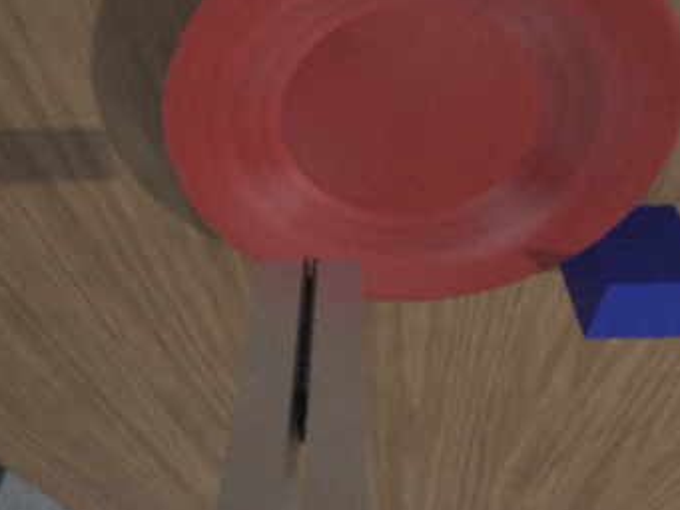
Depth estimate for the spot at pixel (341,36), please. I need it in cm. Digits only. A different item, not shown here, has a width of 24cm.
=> 14.3
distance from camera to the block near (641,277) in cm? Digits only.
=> 18.1
